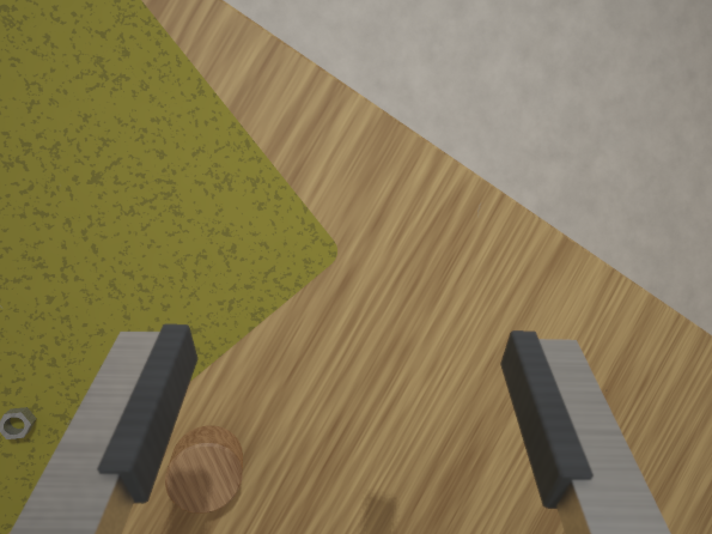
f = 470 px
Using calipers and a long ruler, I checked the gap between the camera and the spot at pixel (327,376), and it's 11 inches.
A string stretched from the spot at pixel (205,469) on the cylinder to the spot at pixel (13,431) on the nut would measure 4 inches.
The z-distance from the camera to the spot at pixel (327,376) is 11 inches.
